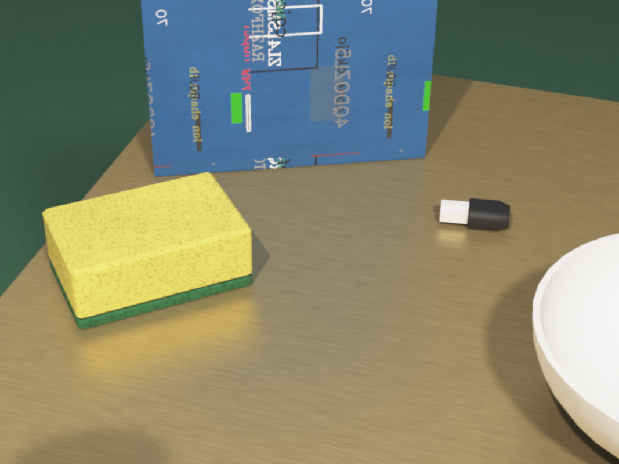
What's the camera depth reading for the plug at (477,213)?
around 62.7 cm
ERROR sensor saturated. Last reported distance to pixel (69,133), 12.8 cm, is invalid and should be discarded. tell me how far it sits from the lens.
around 197 cm
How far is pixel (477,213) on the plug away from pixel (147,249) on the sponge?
around 18.1 cm
